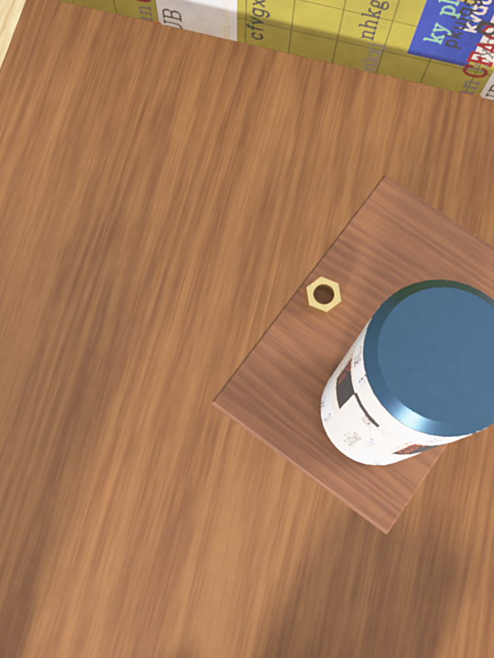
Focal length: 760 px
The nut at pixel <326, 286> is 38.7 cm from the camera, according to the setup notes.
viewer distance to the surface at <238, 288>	65.8 cm
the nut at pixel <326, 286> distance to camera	38.7 cm
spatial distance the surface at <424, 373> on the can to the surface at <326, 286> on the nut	14.7 cm
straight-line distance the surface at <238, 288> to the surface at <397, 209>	27.1 cm
